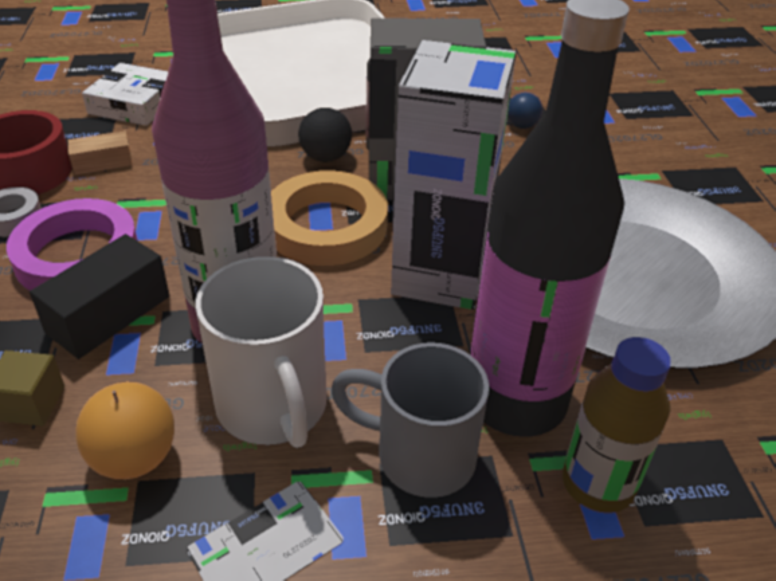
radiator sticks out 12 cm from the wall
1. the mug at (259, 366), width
7.9 cm
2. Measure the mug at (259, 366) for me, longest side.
13 cm
